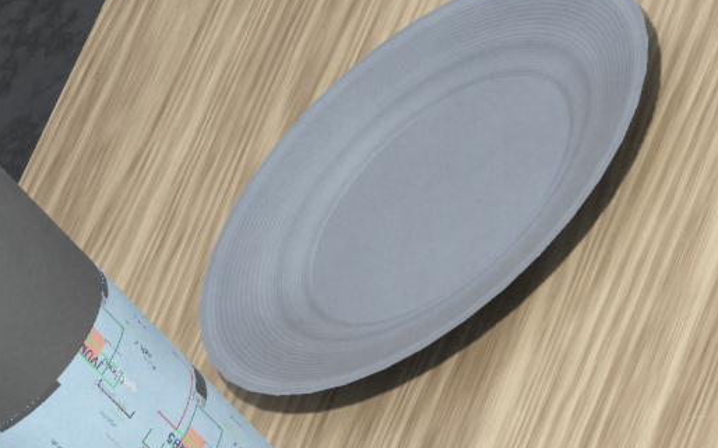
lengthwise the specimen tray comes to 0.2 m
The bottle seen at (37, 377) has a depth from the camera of 2.5 m.
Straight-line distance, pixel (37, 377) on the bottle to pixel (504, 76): 0.3 m.
